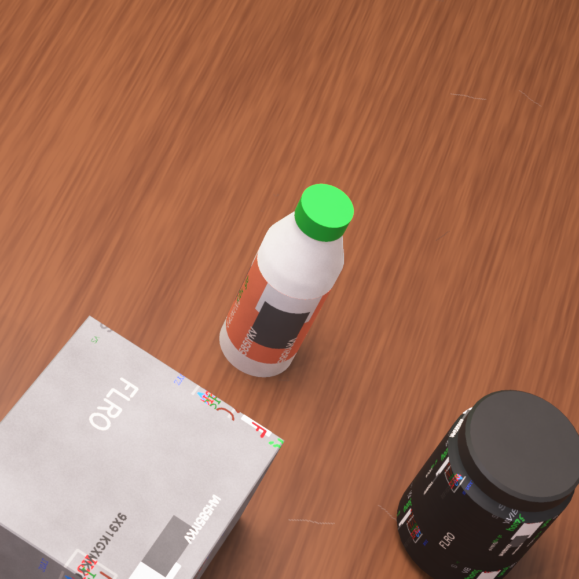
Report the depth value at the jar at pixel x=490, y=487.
887 millimeters

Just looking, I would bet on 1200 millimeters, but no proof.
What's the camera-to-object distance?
887 millimeters

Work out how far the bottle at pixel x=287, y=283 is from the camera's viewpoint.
938 millimeters

